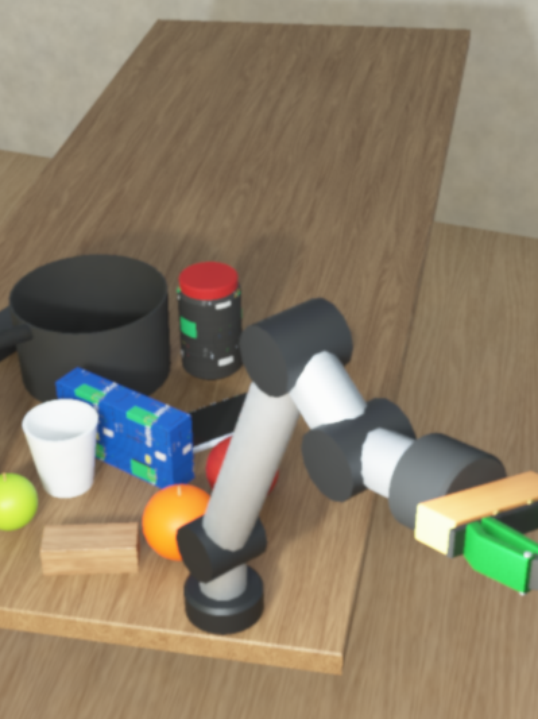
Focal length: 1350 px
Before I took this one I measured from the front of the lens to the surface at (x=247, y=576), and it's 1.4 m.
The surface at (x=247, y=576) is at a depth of 1.4 m.
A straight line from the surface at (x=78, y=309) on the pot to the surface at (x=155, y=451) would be 0.38 m long.
